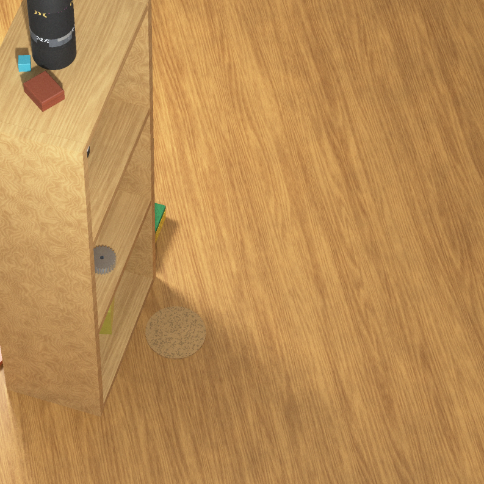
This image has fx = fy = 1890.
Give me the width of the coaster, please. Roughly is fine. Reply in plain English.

Something like 10 cm.

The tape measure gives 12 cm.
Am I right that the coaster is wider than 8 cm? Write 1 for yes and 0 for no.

1

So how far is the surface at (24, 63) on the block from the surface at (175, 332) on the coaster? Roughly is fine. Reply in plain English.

It comes to 92 cm.

